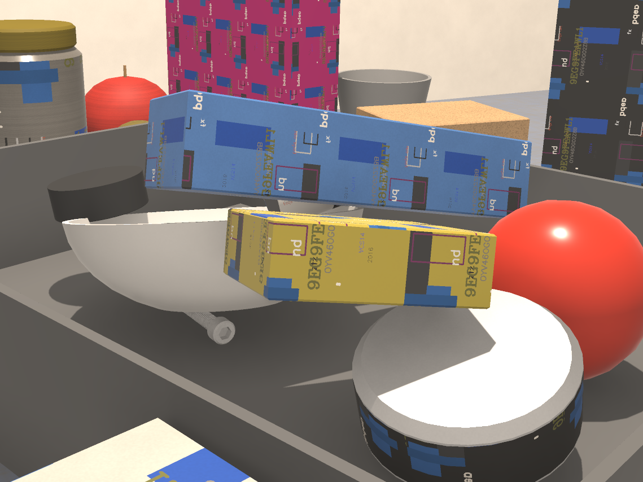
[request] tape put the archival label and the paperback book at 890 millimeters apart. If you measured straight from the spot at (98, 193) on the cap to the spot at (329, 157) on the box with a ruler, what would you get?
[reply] 140 millimeters
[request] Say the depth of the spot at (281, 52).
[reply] 718 millimeters
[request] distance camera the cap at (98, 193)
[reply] 447 millimeters
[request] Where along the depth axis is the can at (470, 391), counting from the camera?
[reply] 304 millimeters
